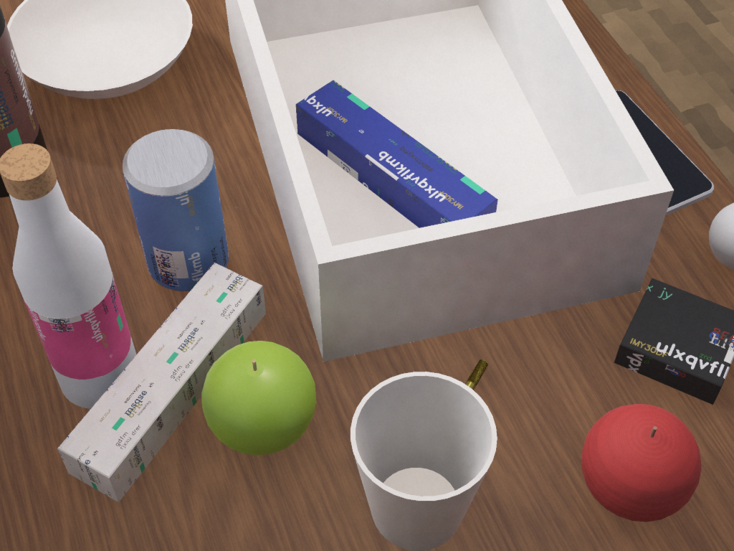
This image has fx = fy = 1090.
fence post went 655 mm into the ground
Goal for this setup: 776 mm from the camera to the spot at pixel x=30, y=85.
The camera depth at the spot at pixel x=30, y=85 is 1014 mm.
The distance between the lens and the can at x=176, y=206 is 785 mm.
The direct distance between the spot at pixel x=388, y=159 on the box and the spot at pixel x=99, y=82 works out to 299 mm.
